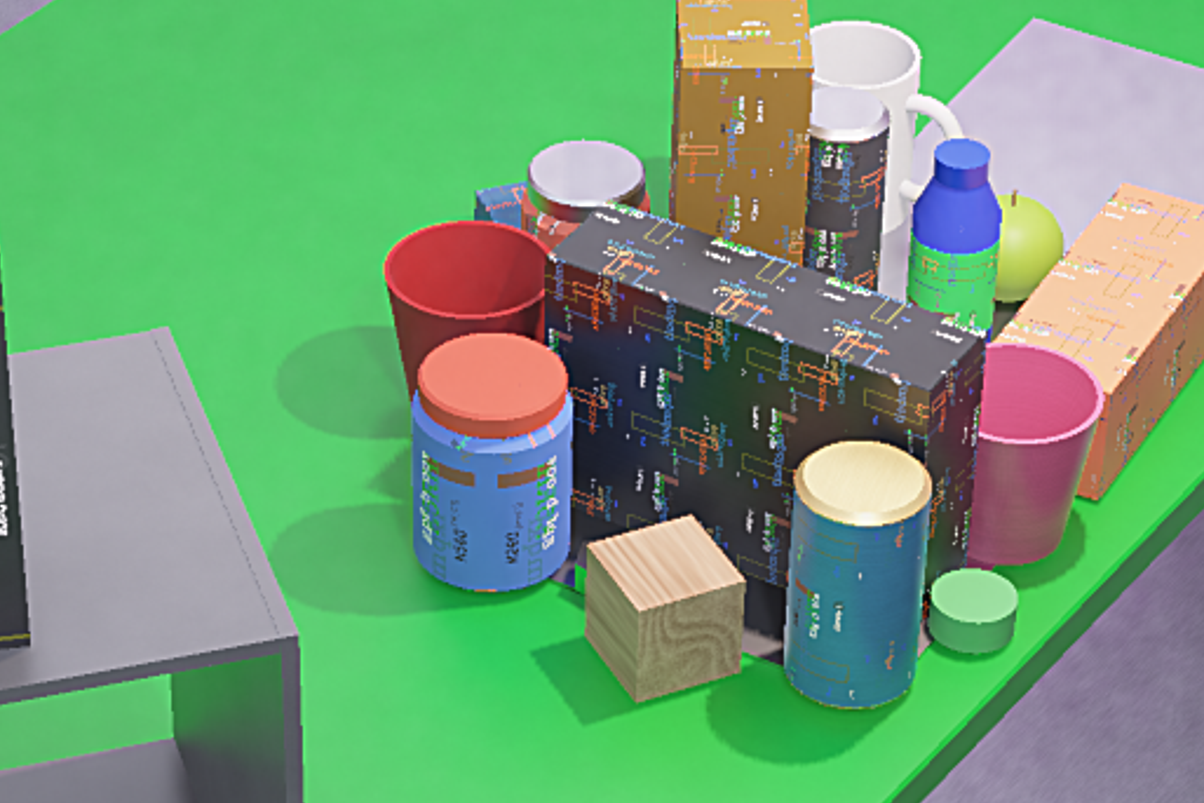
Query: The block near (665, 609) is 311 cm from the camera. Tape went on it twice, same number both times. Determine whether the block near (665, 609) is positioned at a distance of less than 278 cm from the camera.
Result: no
